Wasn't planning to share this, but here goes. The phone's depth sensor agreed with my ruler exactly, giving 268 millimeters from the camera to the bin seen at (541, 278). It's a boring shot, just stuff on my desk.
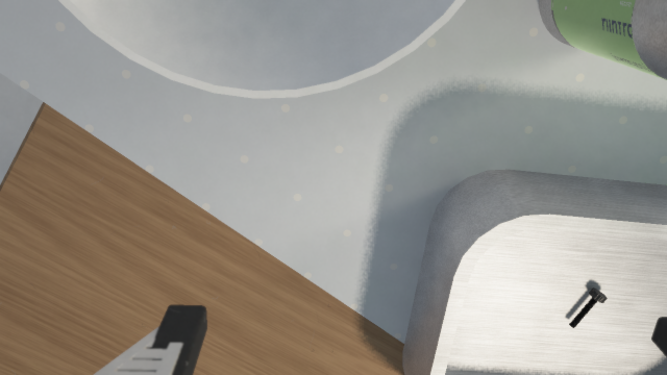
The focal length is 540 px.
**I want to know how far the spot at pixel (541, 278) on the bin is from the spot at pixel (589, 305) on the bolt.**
Roughly 28 millimeters.

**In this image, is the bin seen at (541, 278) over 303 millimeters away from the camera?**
No.

